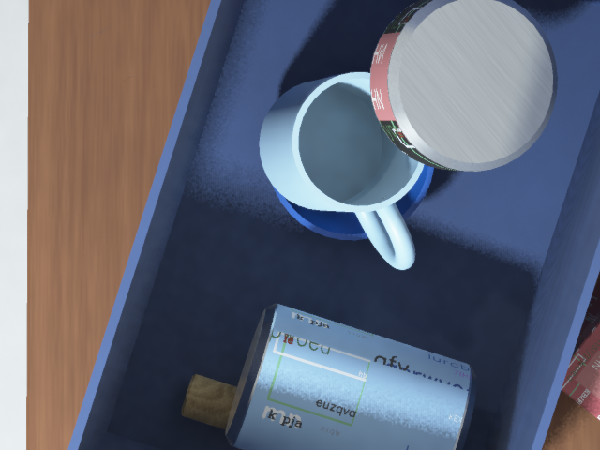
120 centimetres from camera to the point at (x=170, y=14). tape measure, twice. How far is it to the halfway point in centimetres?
That comes to 60 centimetres.
